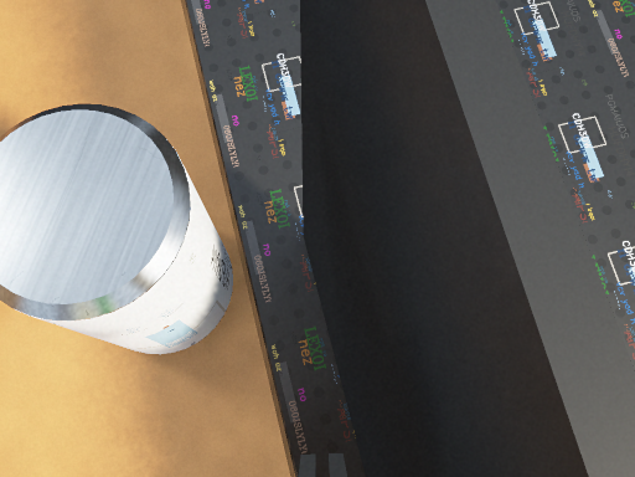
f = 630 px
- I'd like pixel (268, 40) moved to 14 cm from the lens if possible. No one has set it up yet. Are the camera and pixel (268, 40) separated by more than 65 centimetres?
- Yes.
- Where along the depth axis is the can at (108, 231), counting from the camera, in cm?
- 17.8 centimetres.
